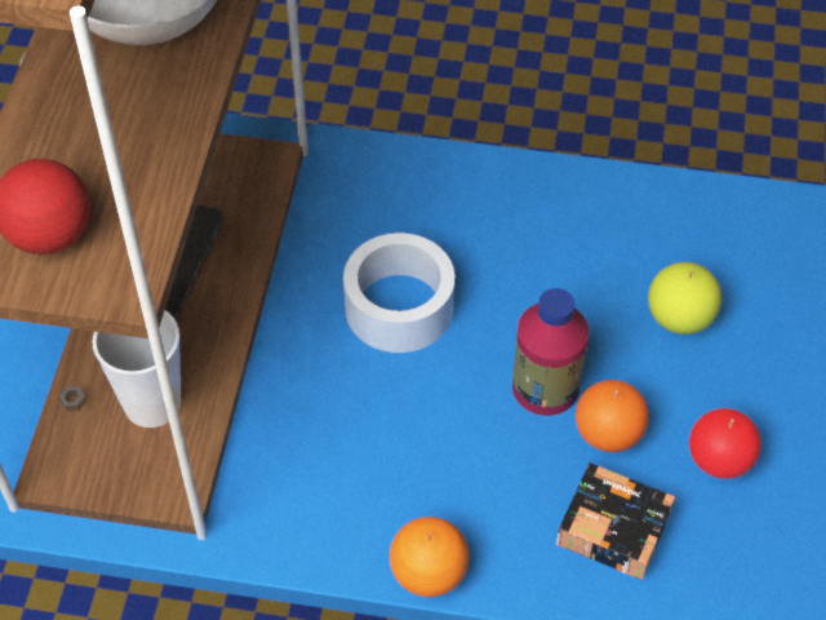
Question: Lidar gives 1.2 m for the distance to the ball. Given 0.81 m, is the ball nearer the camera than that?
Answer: nope

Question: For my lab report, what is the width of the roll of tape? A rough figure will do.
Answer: approx. 0.11 m

